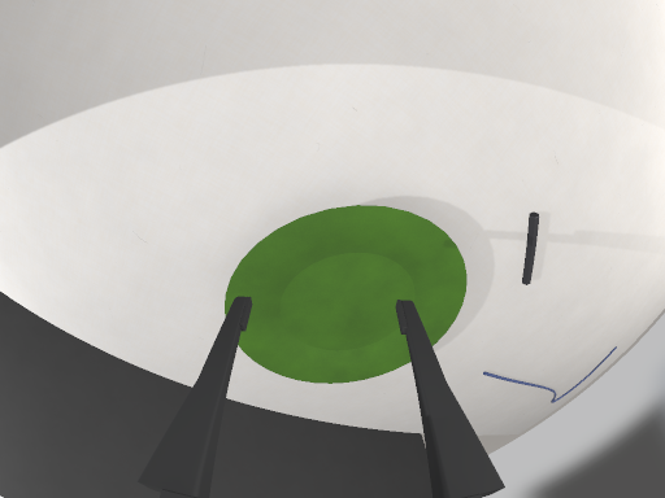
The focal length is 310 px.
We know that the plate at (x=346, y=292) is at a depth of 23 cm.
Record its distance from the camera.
23 cm
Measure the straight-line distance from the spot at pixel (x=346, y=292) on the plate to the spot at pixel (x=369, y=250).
4 cm
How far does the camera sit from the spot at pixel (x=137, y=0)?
10.5 cm
